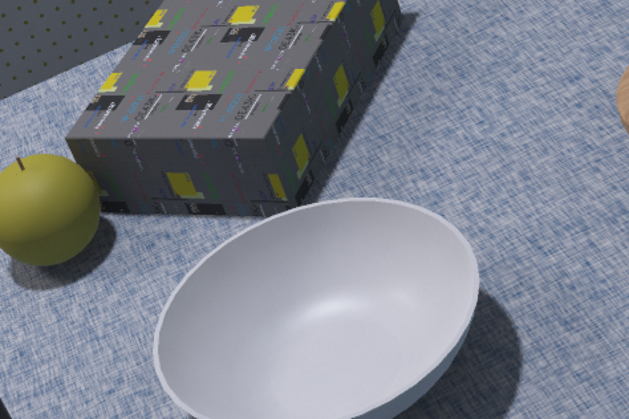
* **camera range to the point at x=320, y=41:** 1.07 meters
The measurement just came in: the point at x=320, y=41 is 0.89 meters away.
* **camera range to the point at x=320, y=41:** 0.89 meters
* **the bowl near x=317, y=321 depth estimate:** 0.79 meters
